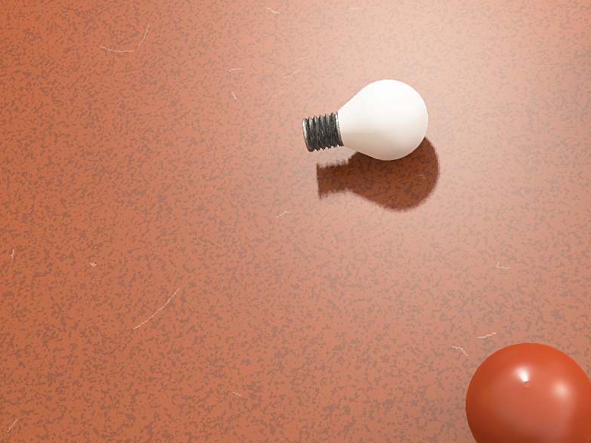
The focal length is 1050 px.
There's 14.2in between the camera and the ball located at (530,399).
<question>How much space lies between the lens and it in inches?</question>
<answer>14.2in</answer>
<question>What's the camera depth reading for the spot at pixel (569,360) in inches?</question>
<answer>about 14.7in</answer>
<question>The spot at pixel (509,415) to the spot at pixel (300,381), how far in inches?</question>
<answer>about 4in</answer>
